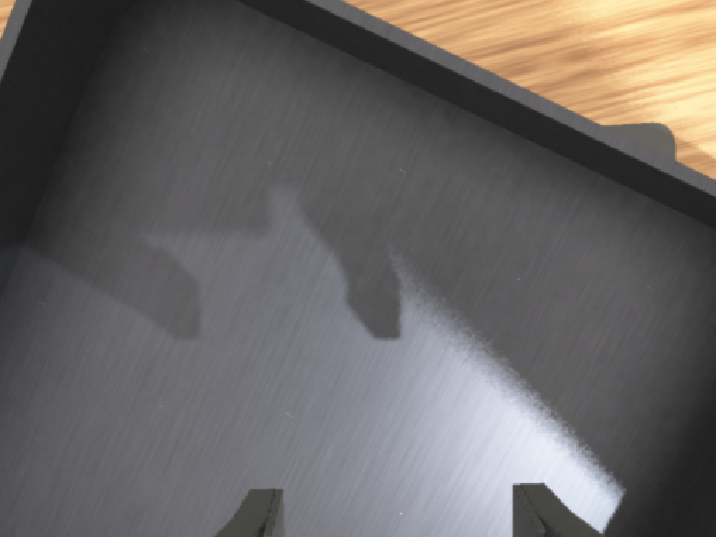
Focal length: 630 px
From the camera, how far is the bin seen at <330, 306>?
About 9.9 in.

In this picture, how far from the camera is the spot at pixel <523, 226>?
About 9.7 in.

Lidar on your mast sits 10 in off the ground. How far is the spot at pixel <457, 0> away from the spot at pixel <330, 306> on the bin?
About 5 in.

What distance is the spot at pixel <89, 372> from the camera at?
About 10.1 in.

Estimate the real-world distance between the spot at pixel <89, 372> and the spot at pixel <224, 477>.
About 2.7 in.

